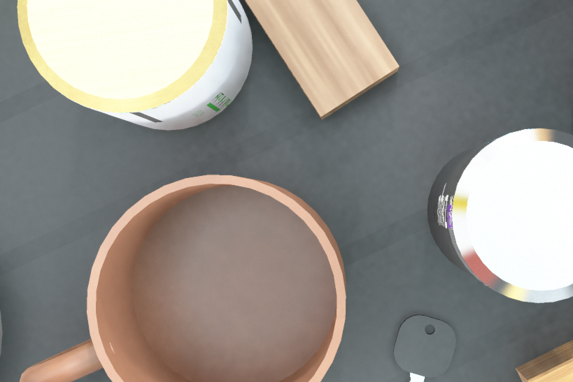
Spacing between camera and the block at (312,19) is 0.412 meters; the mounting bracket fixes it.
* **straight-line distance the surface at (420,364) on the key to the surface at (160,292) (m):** 0.084
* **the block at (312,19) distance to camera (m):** 0.412
